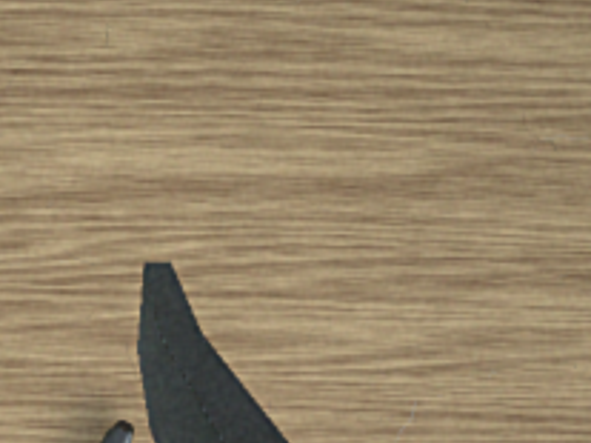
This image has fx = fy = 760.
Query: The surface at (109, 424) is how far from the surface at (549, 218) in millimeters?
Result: 171 mm
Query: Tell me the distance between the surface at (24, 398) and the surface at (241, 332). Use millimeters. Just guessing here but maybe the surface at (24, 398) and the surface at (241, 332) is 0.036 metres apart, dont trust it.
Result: 84 mm
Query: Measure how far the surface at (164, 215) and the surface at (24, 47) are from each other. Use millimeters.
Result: 73 mm
